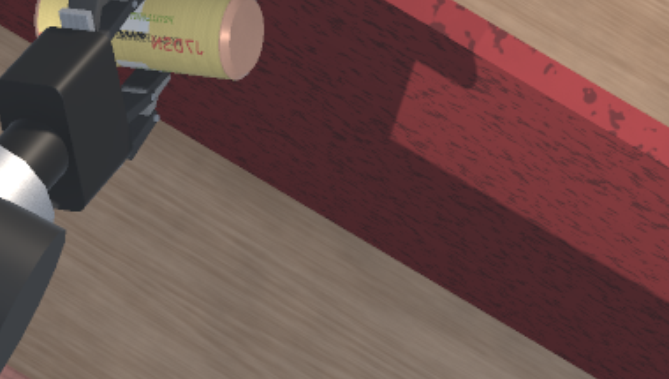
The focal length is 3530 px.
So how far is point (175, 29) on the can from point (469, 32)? 0.19 m
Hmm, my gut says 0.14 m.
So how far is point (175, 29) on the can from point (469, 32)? 0.19 m
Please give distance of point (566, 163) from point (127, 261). 1.06 m
